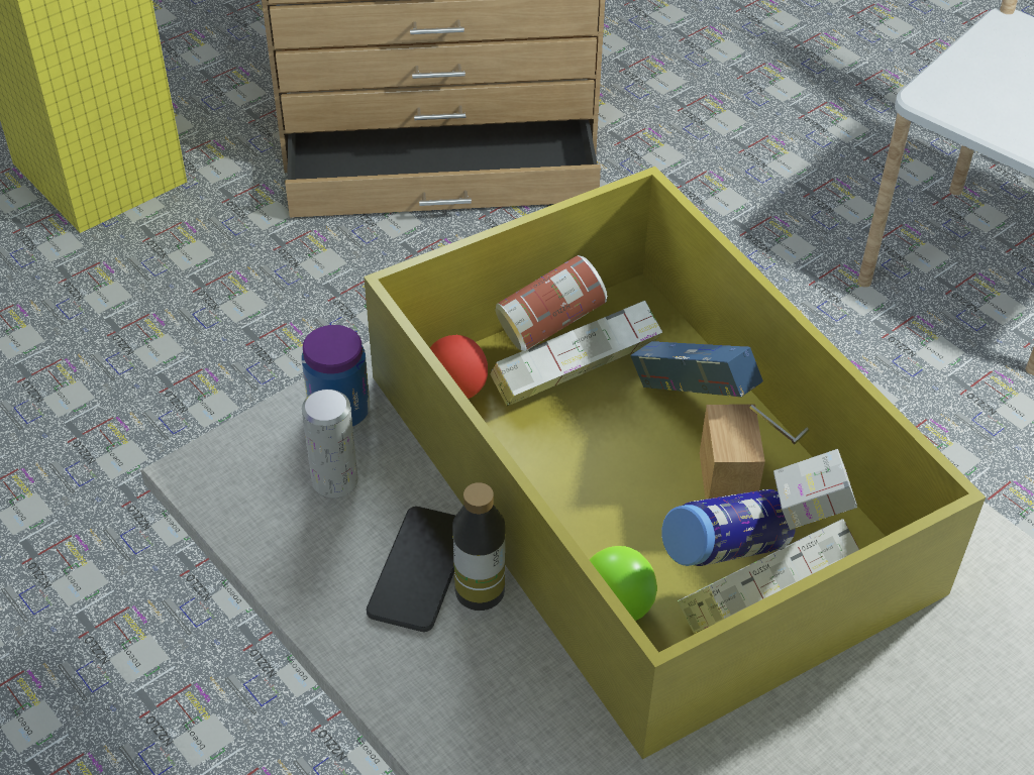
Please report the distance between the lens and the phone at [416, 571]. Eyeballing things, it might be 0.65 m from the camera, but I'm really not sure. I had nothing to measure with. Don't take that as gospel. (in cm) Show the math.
Physical size ≈ 7.5 cm
Edges: (388, 557), (450, 581)
Size in pixels = √((450 - 388)² + (581 - 557)²) = 66 px
Focal length ≈ 1540 px
Distance = focal length × physical size / size in pixels = 1540 × 7.5 / 66 = 175.0 cm
